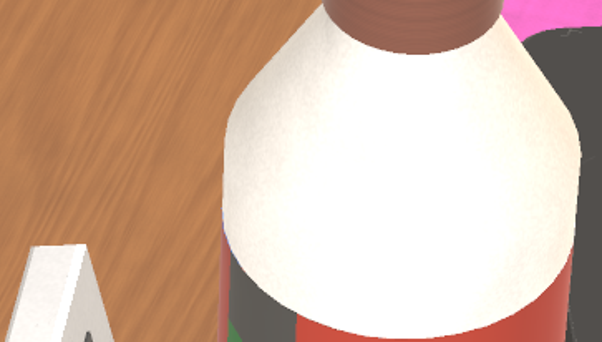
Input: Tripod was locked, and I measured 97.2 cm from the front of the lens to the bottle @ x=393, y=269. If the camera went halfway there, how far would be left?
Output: That would be 48.6 cm.
